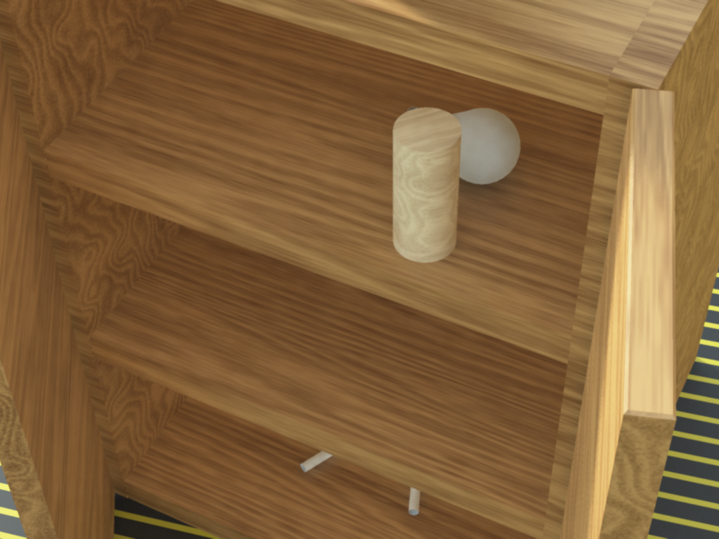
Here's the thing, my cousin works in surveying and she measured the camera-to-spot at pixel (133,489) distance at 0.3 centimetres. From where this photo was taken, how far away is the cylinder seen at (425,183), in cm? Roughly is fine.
The cylinder seen at (425,183) sits about 56 centimetres away.
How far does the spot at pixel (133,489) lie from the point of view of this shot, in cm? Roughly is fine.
That 0.3 centimetres doesn't fit this picture. I'd estimate 85 centimetres.
